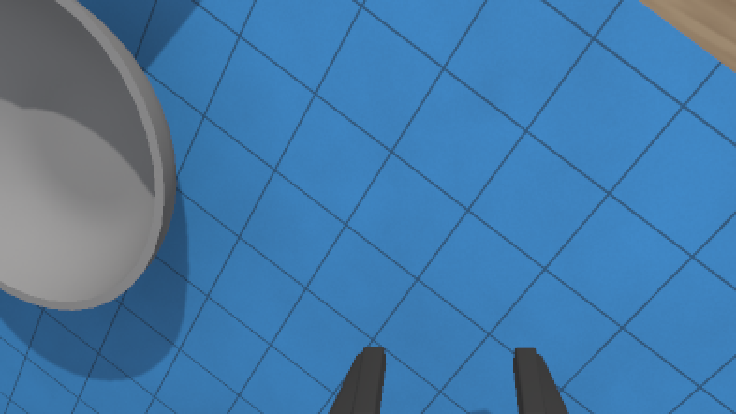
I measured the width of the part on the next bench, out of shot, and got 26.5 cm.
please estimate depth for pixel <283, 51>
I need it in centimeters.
Close to 17.2 cm.

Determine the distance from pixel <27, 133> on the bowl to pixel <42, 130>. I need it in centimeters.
Somewhere around 0.7 cm.

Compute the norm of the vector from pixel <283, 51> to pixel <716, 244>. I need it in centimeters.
About 13.4 cm, straight-line.

